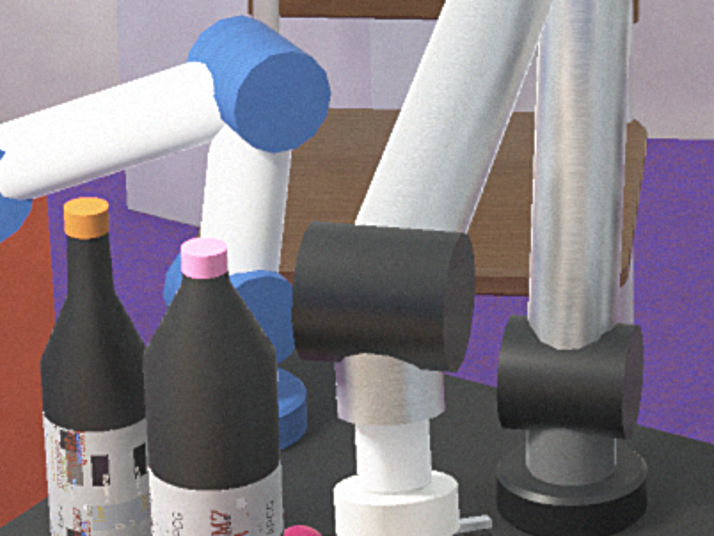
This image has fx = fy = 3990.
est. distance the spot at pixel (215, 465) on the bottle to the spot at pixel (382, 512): 0.9 feet
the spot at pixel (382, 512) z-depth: 7.7 feet
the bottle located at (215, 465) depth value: 8.6 feet
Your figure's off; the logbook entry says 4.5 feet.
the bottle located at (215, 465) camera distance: 4.5 feet
